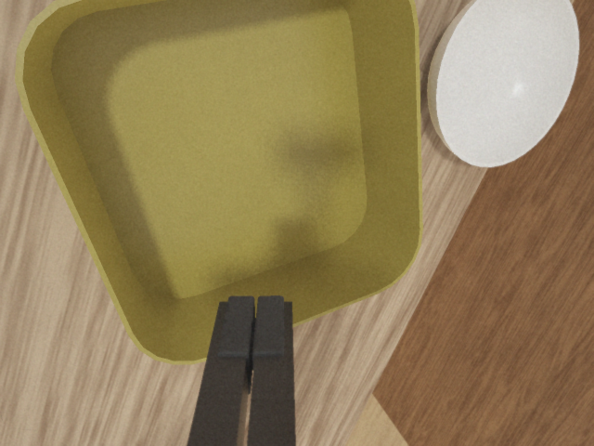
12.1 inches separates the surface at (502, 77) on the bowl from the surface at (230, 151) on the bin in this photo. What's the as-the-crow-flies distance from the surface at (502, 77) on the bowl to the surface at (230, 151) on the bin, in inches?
A string stretched from the surface at (502, 77) on the bowl to the surface at (230, 151) on the bin would measure 12.1 inches.
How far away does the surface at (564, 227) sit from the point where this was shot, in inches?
The surface at (564, 227) has a depth from the camera of 26.9 inches.
